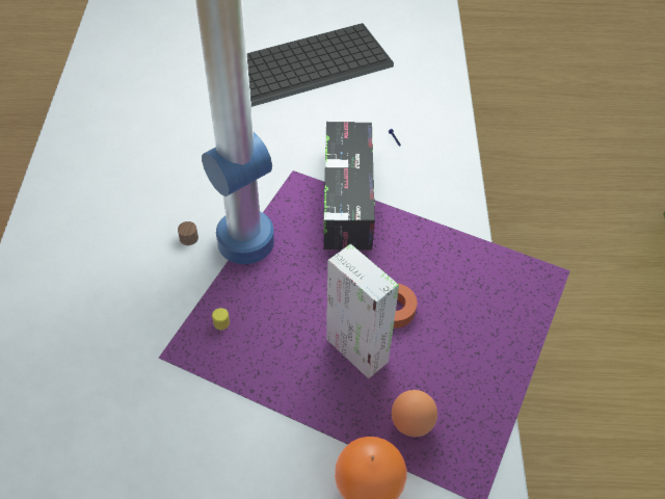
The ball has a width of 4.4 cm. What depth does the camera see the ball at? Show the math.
Actual size = 4.4 cm (from the question)
Endpoints: (392, 413), (436, 413)
Size in pixels = 436 − 392 = 44 px
Focal length ≈ 770 px
Distance from the camera = focal length × actual size ÷ size in pixels = 770 × 4.4 ÷ 44 = 77.0 cm
